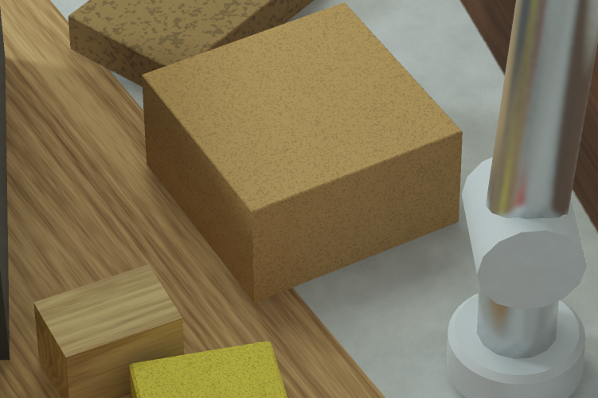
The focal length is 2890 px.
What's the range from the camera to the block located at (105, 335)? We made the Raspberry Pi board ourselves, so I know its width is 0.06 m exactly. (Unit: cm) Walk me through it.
Real size ≈ 9.6 cm
Edge pixels: (41, 362), (180, 315)
Apparent size = √((180 − 41)² + (362 − 315)²) = 147 px
Depth = focal length × real size ÷ apparent size = 2890 × 9.6 ÷ 147 = 188.7 cm
